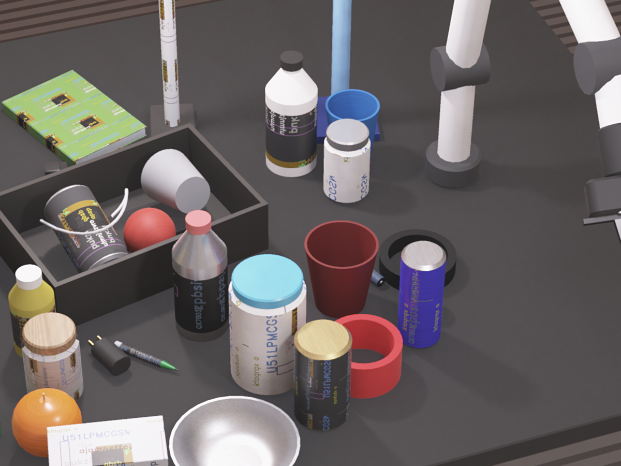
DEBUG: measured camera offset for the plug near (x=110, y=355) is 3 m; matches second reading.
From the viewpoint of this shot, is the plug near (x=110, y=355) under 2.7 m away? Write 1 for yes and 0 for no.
0
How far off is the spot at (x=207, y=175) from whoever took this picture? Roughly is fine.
3.3 m
